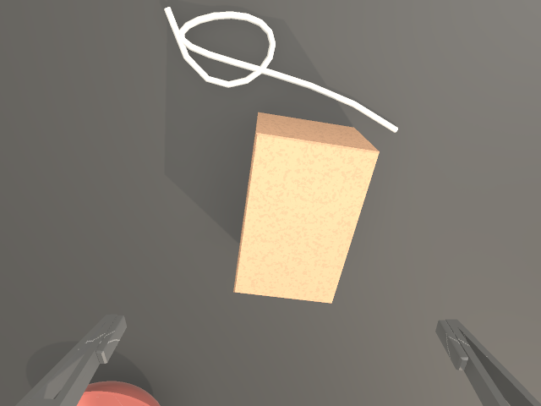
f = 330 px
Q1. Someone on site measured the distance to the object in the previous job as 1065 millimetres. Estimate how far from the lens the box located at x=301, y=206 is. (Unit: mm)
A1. roughly 147 millimetres

